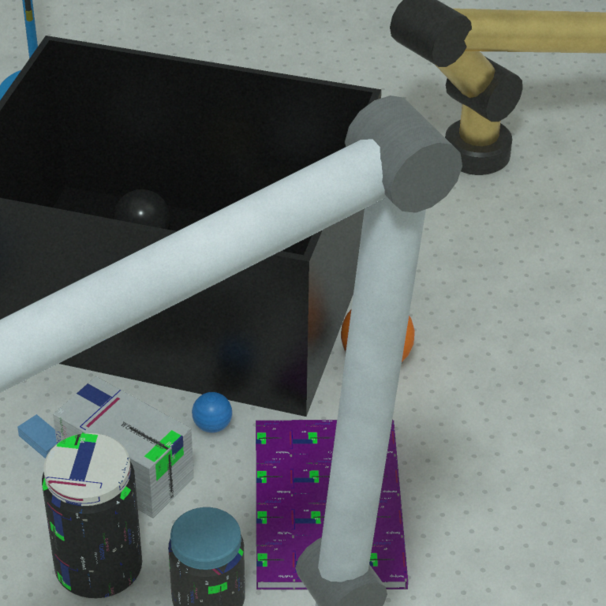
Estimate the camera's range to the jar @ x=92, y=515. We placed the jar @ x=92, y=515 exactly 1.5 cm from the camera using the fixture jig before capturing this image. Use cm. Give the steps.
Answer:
1.5 cm can't be right, so I'll go by the picture.
True size ≈ 8.4 cm
Opposite edges: (47, 519), (137, 511)
Size in pixels = √((137 - 47)² + (519 - 511)²) = 90 px
Focal length ≈ 1640 px
Distance = focal length × true size / size in pixels = 1640 × 8.4 / 90 = 153.1 cm
